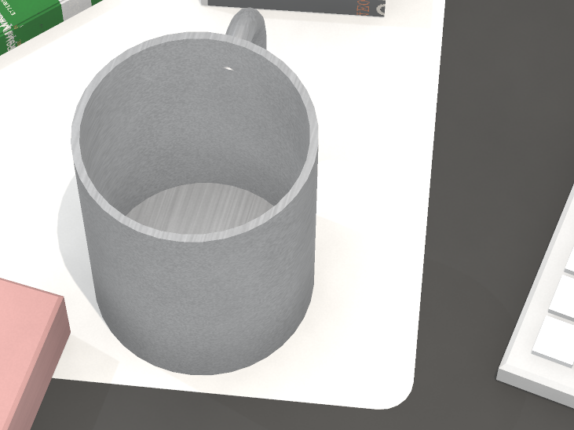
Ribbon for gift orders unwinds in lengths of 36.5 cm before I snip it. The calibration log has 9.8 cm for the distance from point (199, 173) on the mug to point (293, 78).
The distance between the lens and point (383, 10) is 84 cm.
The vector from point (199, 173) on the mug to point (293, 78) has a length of 9.8 cm.
